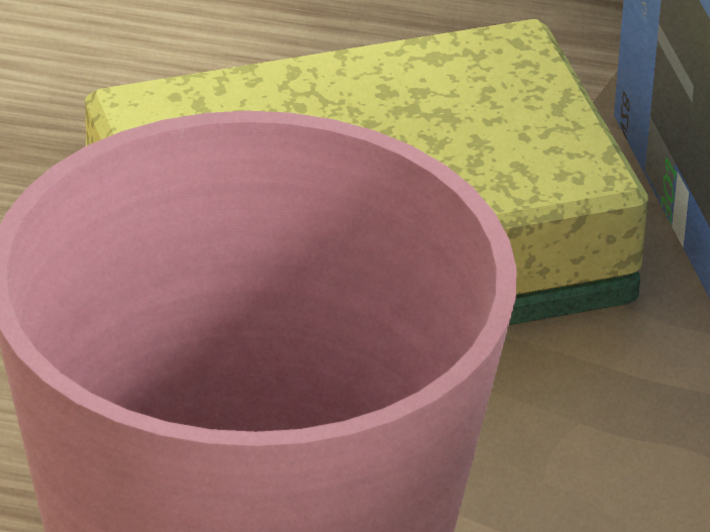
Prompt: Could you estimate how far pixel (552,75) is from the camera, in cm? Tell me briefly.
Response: Roughly 69.9 cm from the viewpoint.

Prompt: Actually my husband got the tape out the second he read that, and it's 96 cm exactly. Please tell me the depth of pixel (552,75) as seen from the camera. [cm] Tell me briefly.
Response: Using the given value, 96 cm.

